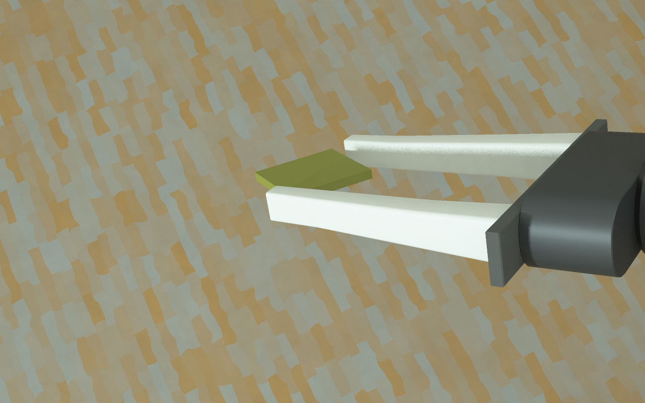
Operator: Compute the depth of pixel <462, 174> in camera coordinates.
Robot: 1621 mm
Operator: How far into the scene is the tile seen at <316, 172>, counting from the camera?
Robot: 504 mm
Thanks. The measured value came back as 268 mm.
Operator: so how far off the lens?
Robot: 268 mm
